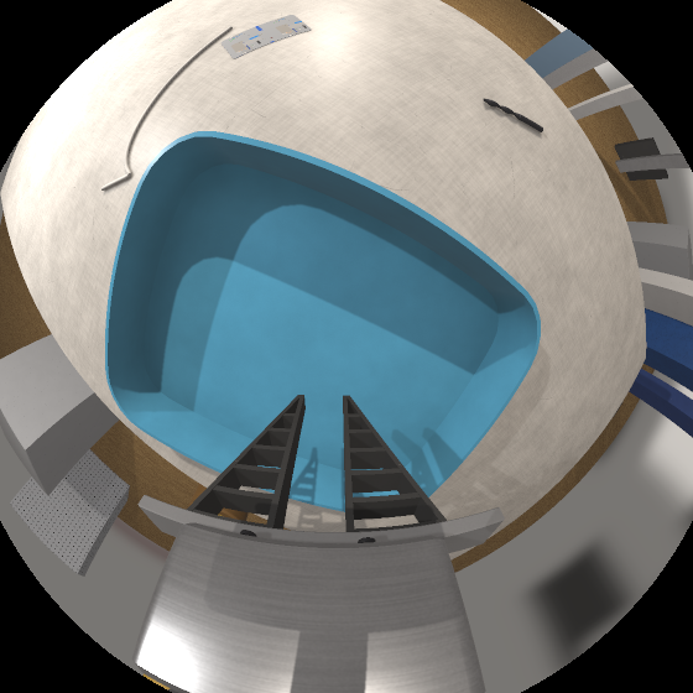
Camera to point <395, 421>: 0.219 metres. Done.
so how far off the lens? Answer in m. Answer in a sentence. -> Measured from the camera, point <395, 421> is 0.219 metres away.
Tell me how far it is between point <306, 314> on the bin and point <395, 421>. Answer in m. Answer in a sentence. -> Point <306, 314> on the bin and point <395, 421> are 0.128 metres apart.
